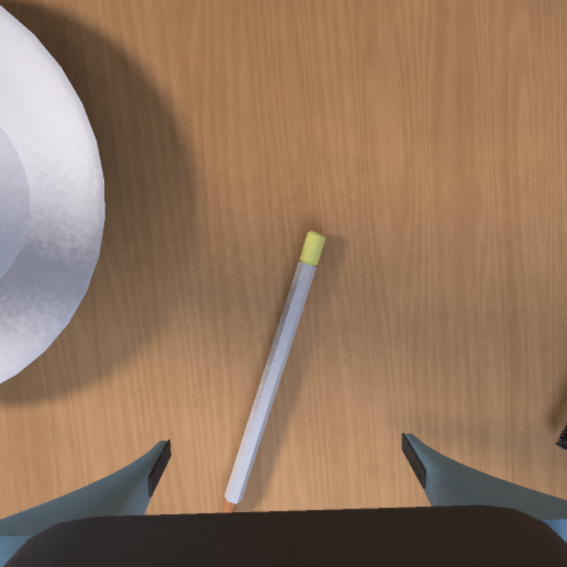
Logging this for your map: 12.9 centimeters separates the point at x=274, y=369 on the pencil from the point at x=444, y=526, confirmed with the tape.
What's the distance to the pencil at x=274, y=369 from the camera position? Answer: Around 19.3 centimeters
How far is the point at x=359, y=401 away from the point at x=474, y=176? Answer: Around 10.7 centimeters
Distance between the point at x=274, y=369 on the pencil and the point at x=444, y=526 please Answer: 12.9 centimeters
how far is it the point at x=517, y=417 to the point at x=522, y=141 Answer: Around 11.9 centimeters
